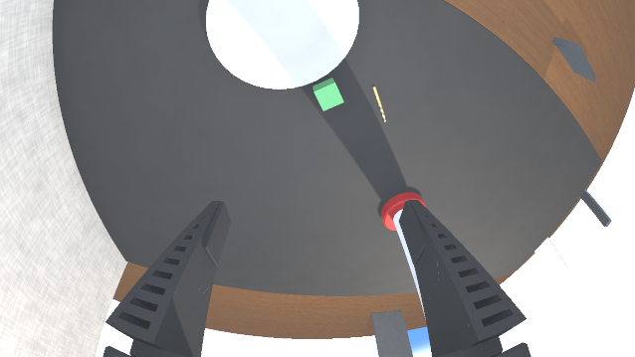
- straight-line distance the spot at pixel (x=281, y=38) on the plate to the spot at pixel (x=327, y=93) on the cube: 8.9 centimetres
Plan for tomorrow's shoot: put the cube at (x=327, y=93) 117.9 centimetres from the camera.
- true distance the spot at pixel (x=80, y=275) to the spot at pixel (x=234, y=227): 45.4 centimetres
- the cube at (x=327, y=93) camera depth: 25.6 centimetres
